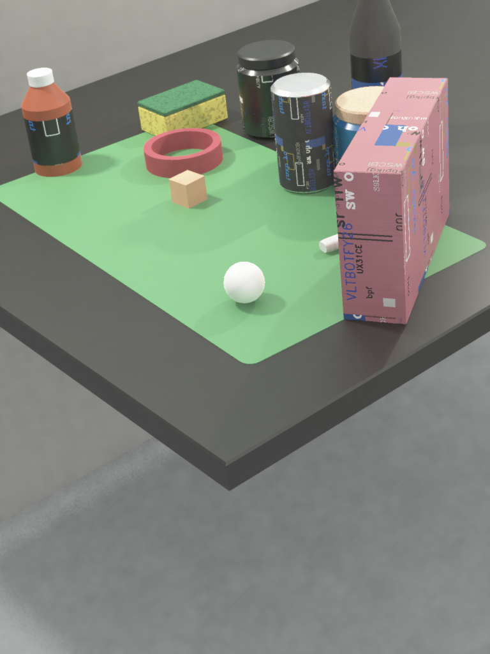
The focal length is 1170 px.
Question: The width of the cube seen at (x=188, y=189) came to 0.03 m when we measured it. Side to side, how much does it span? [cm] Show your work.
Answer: Physical size = 3.0 cm (as stated)
There's nothing to calculate: the width is 3.0 cm.
